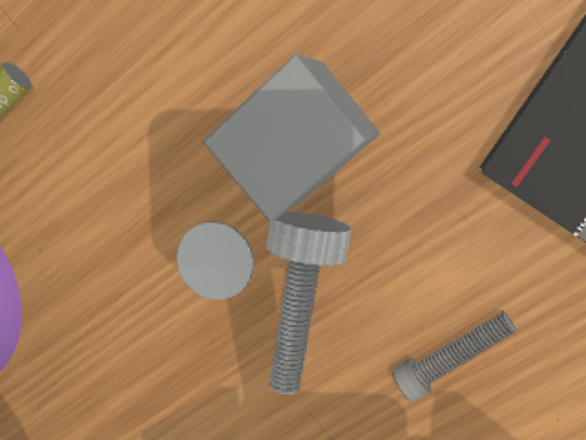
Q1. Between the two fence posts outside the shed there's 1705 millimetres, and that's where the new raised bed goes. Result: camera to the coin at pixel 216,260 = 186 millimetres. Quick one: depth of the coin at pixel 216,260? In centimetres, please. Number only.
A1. 18.6

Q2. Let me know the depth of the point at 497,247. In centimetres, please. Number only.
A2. 17.1

